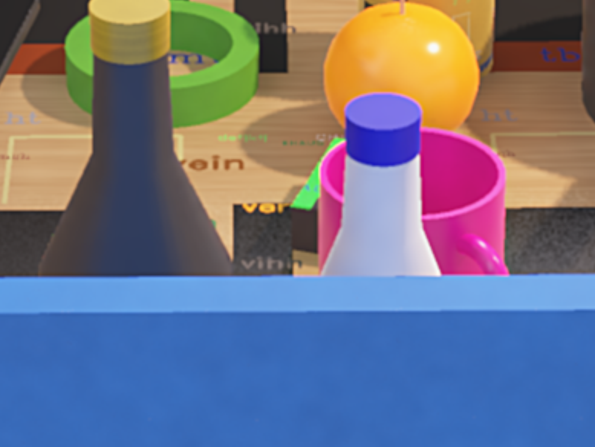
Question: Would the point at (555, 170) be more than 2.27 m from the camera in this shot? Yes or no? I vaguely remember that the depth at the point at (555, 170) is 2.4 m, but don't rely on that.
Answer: no

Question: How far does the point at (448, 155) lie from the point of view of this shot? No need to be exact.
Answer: 1.7 m

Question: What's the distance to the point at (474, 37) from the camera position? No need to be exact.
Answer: 1.9 m

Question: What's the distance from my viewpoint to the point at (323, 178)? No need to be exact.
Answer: 1.66 m

